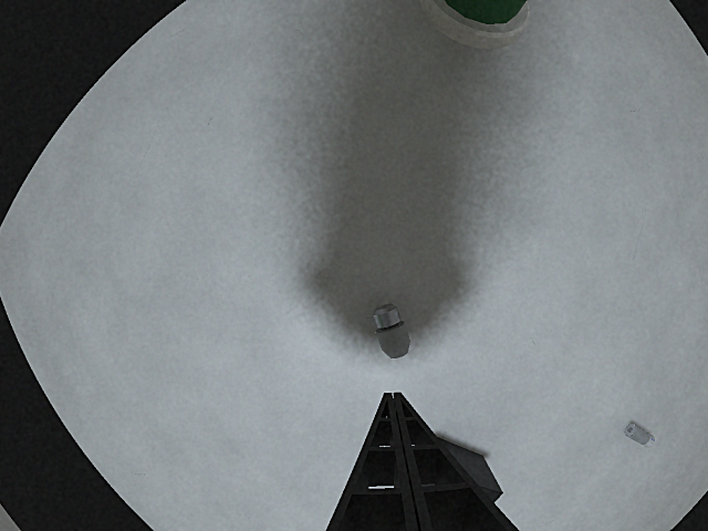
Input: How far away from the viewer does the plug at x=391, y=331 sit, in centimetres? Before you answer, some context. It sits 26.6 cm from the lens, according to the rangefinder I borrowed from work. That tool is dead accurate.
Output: 26.6
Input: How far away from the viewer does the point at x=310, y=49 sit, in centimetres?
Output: 28
